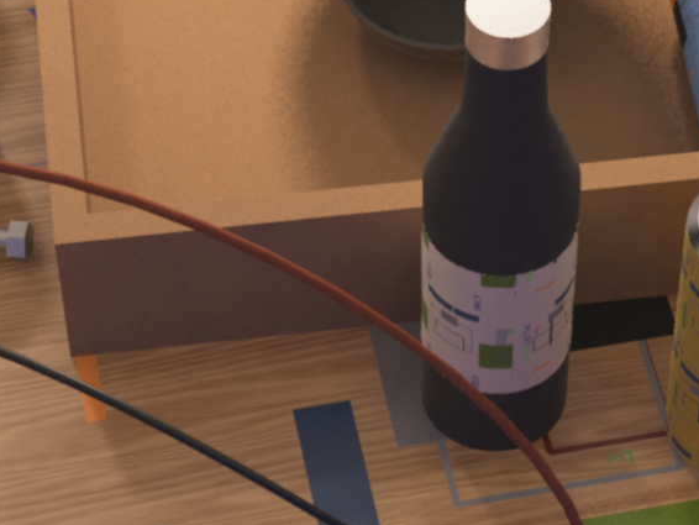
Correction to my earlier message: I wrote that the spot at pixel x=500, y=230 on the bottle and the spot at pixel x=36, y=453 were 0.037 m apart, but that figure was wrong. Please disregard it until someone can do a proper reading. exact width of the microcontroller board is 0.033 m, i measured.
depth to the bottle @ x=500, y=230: 1.146 m
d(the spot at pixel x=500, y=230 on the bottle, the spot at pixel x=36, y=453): 0.233 m
